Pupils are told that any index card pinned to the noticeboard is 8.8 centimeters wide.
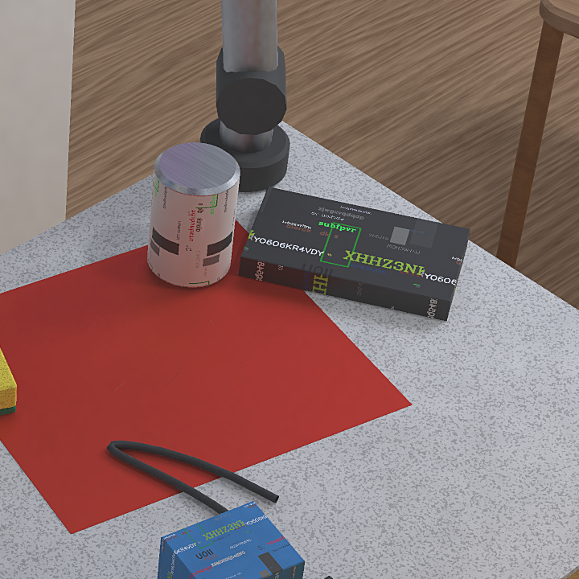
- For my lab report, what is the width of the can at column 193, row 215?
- 7 centimeters
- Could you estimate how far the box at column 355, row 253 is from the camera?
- 204 centimeters
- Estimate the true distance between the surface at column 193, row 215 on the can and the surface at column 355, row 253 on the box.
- 16 centimeters
